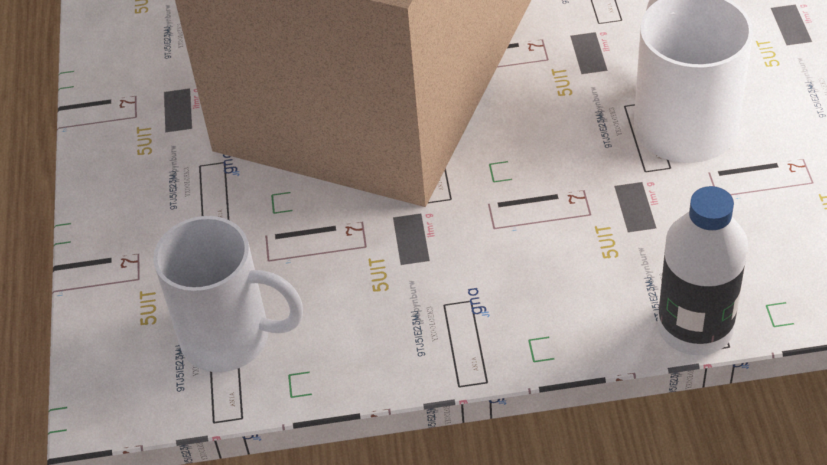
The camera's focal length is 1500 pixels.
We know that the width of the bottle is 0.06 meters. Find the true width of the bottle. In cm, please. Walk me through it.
Actual size ≈ 6.0 cm (your figure)
No estimate is needed, so the answer is 6.0 cm.
